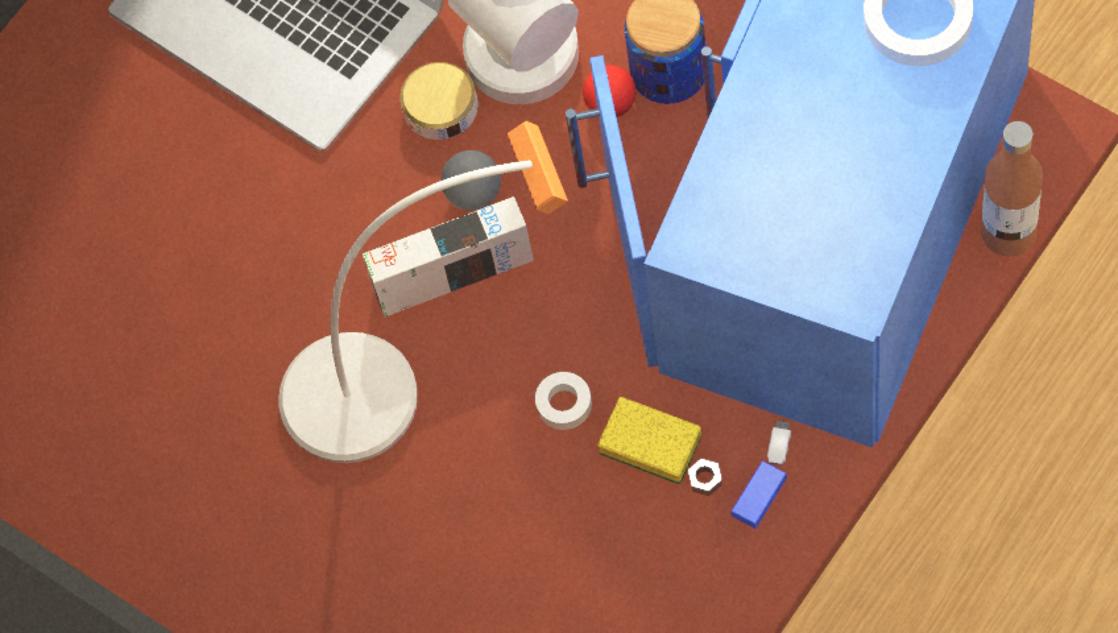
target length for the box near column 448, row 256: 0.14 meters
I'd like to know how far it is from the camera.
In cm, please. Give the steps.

True span ~ 17.6 cm
Opposite edges: (372, 286), (525, 228)
Span in pixels = sqrt((525 - 372)**2 + (286 - 228)**2) = 164 px
Focal length ~ 3280 px
Distance from the camera = focal length * true span / span in pixels = 3280 * 17.6 / 164 = 352.0 cm
